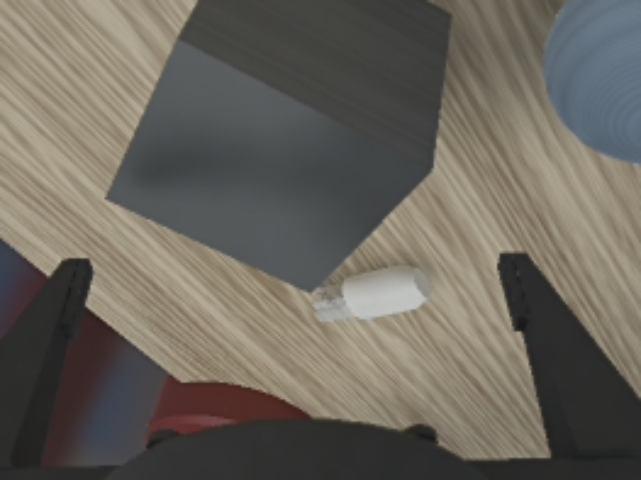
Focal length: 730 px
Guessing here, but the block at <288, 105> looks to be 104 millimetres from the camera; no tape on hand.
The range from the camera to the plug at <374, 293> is 251 millimetres.
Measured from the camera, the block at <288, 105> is 135 millimetres away.
